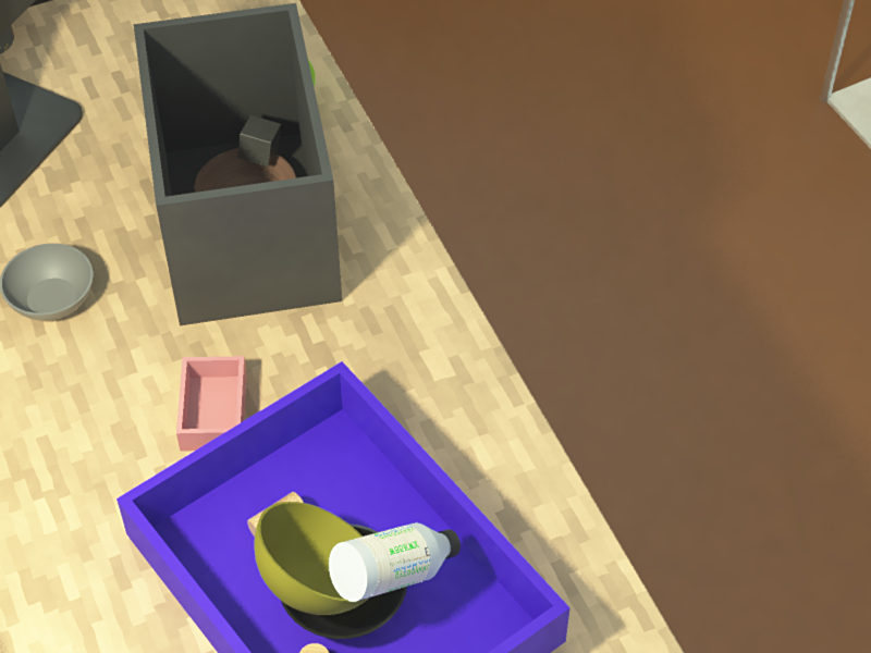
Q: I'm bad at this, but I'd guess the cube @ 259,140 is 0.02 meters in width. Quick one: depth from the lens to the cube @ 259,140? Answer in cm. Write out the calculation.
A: Real size: about 5.1 cm
Edges: (239, 135), (278, 146)
Size in pixels = sqrt((278 - 239)^2 + (146 - 135)^2) = 41 px
Focal length: about 1730 px
Depth = focal length * real size / size in pixels = 1730 * 5.1 / 41 = 215.2 cm
